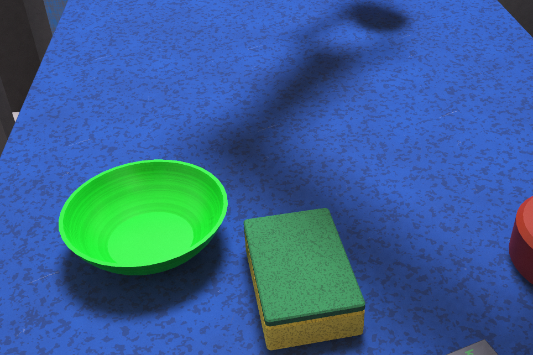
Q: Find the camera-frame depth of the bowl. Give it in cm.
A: 50.5 cm or so.
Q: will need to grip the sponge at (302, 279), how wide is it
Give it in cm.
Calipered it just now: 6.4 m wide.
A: About 6.4 cm, going by the photo. Is 6.4 m a typo?
